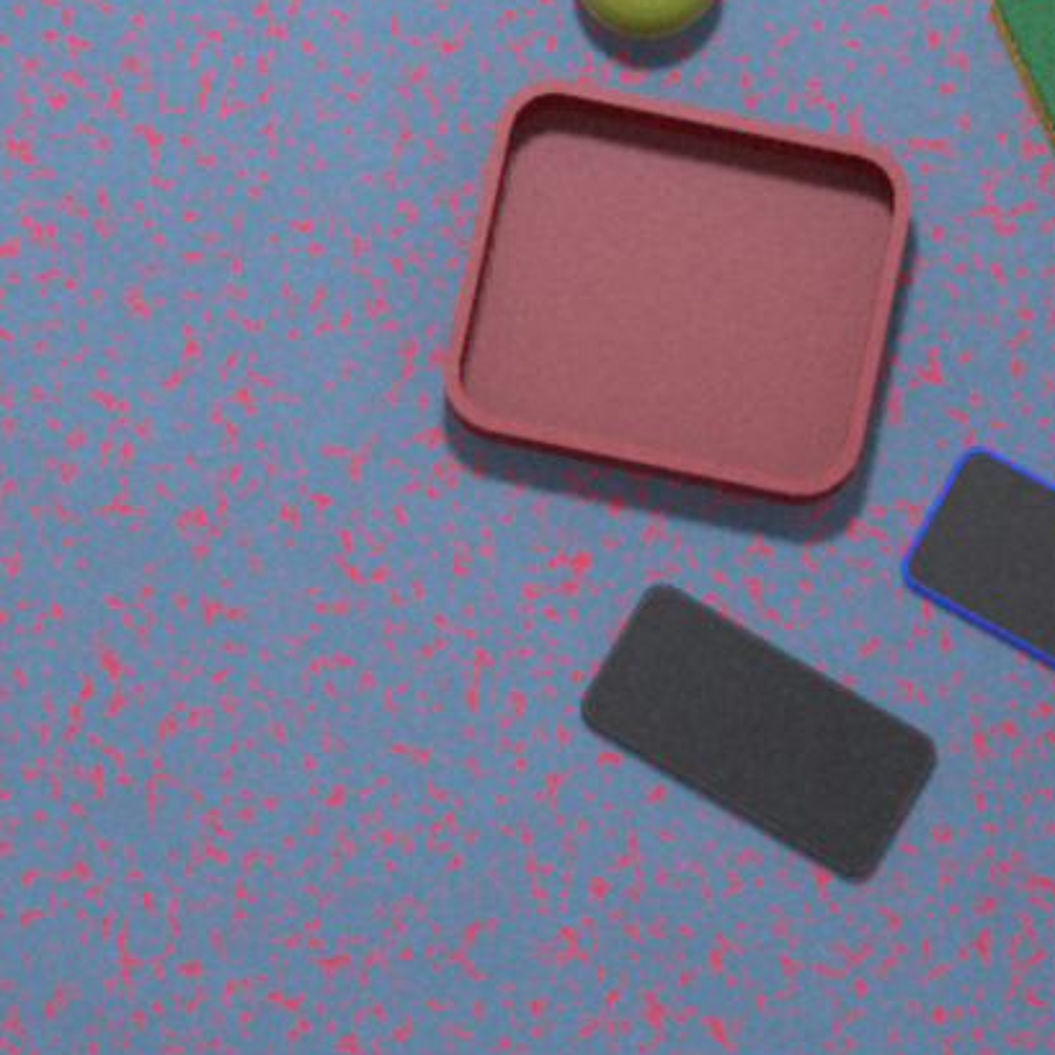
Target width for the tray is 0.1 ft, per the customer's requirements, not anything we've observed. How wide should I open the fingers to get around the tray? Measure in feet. 0.6 ft
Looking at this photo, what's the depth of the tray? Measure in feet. 8.6 ft
